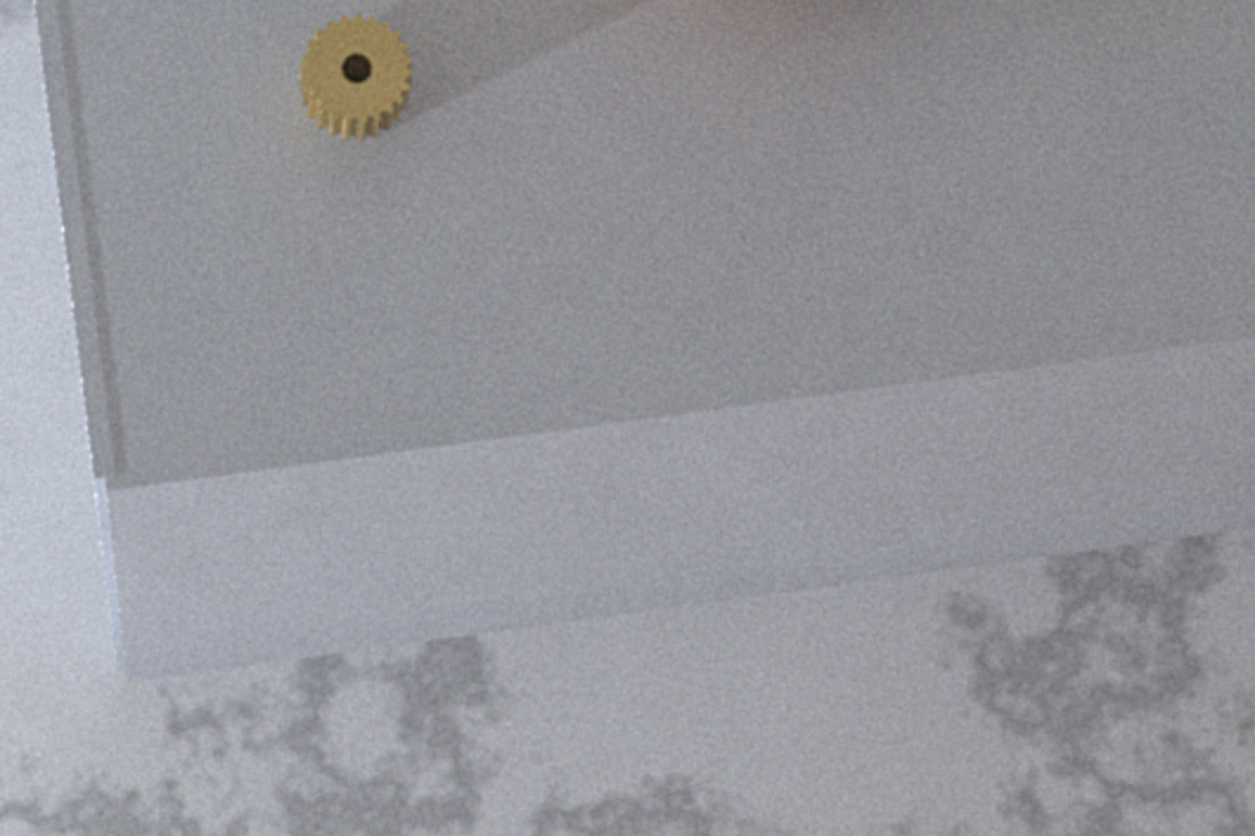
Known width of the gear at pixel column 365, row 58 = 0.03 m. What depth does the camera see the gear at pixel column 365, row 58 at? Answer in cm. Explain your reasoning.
Real size = 3.0 cm (your figure)
Edge pixels: (302, 72), (411, 82)
Size in pixels = √((411 − 302)² + (82 − 72)²) = 109 px
Focal length ≈ 5720 px
Depth = focal length × real size ÷ size in pixels = 5720 × 3.0 ÷ 109 = 157.4 cm
